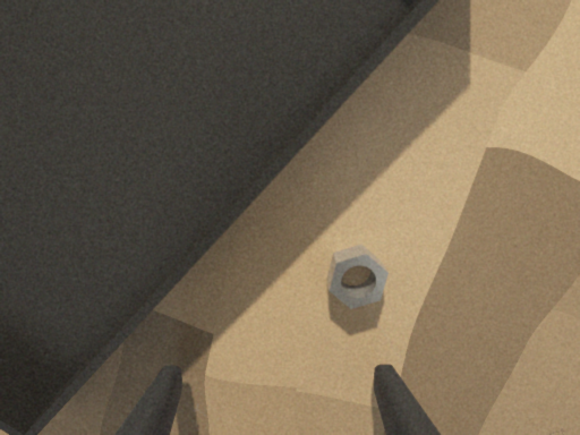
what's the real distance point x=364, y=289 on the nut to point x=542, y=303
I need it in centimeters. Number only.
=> 6
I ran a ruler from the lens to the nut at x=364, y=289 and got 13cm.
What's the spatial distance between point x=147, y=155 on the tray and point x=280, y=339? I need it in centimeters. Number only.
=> 7
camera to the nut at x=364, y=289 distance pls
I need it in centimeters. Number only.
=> 13
